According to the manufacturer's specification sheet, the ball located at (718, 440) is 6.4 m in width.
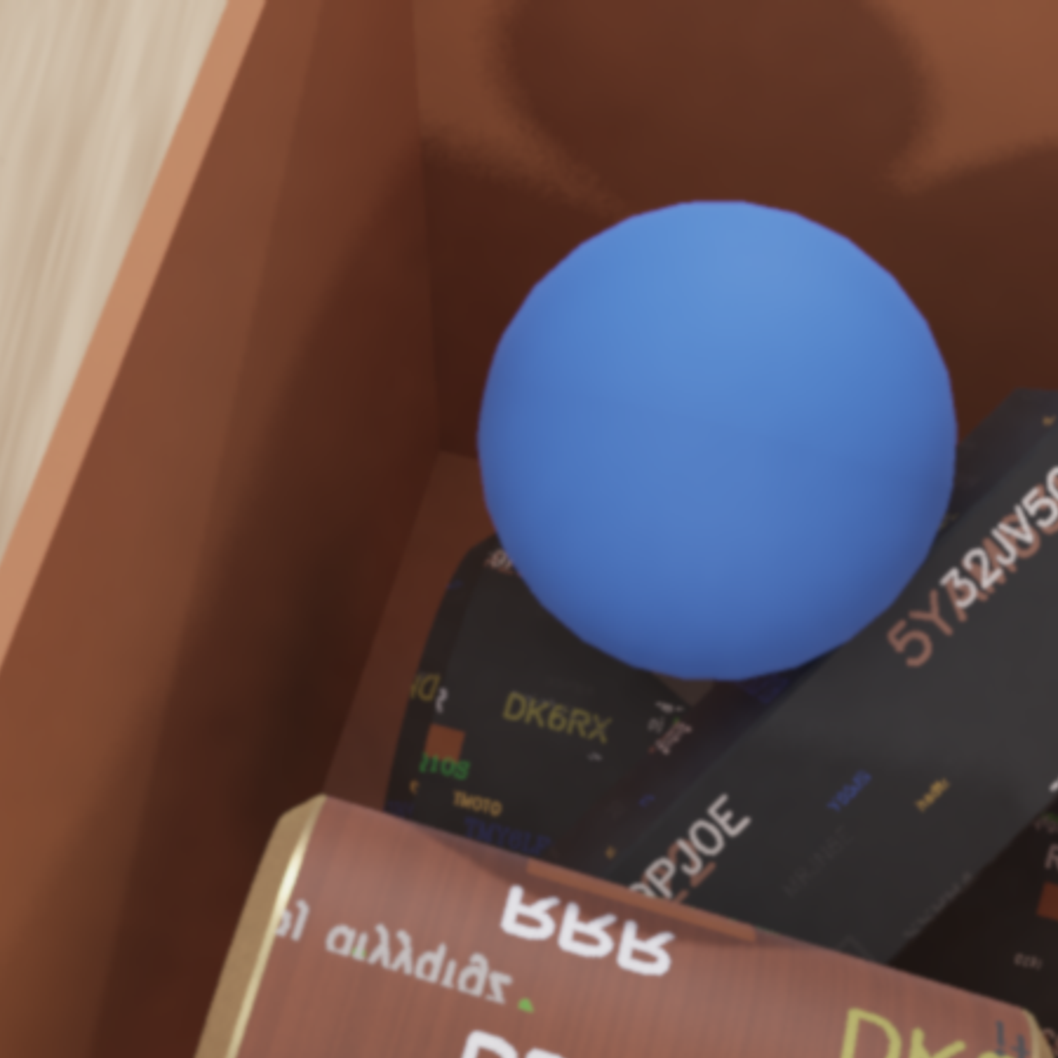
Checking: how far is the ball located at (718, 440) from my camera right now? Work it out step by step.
6.4 m can't be right, so I'll go by the picture.
True size ≈ 6.4 cm
Opposite edges: (480, 440), (953, 440)
Size in pixels = 953 - 480 = 473 px
Focal length ≈ 3230 px
Distance = focal length × true size / size in pixels = 3230 × 6.4 / 473 = 43.7 cm
